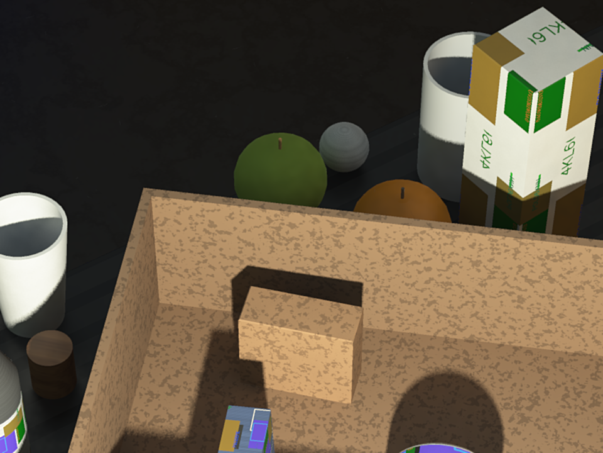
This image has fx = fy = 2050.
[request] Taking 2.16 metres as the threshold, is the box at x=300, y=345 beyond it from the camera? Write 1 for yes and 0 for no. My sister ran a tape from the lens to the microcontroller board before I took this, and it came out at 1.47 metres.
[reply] 0.
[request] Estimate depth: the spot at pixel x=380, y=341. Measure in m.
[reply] About 1.52 metres.
